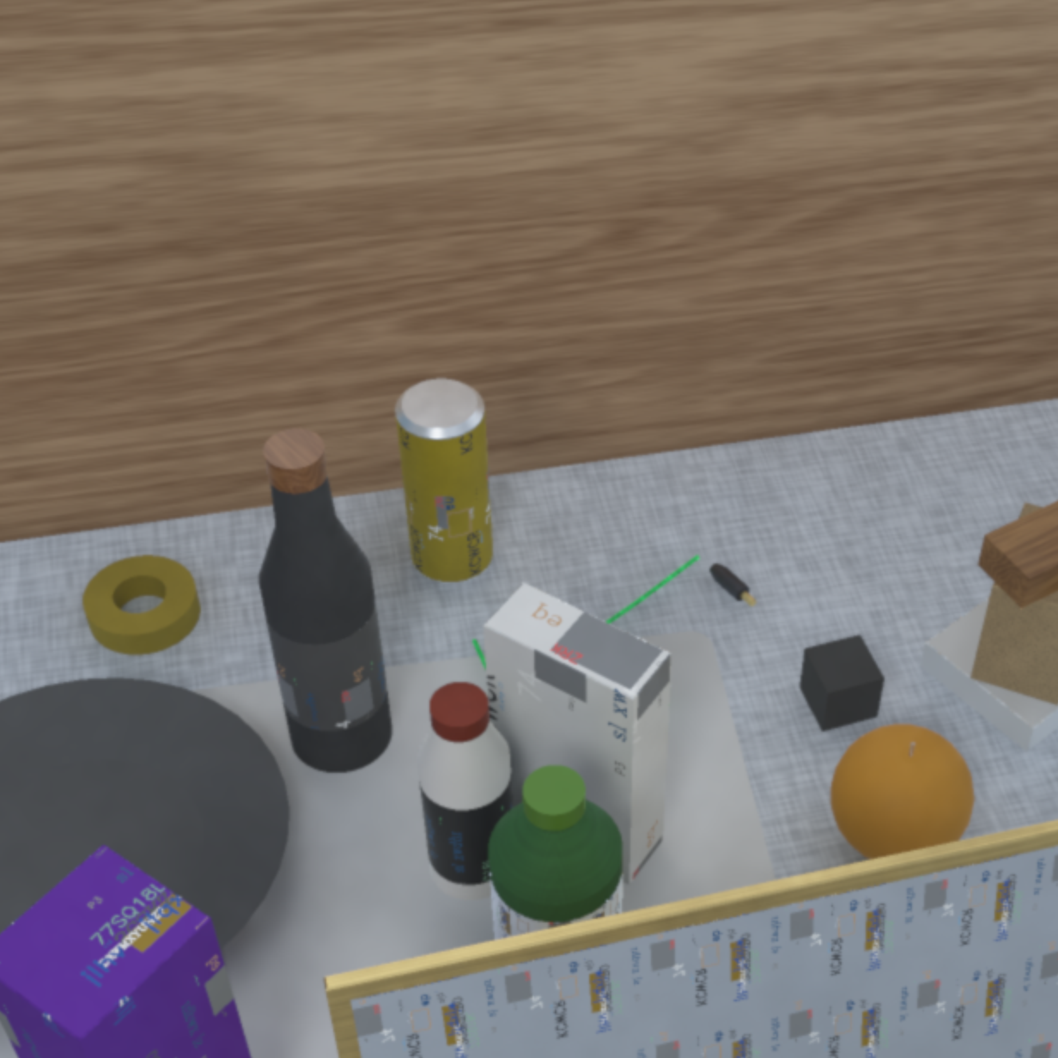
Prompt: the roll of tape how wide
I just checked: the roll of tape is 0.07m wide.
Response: 0.07m

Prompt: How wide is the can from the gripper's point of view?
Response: about 0.05m

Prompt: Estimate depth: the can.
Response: about 1.16m

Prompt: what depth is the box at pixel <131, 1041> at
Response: about 0.8m

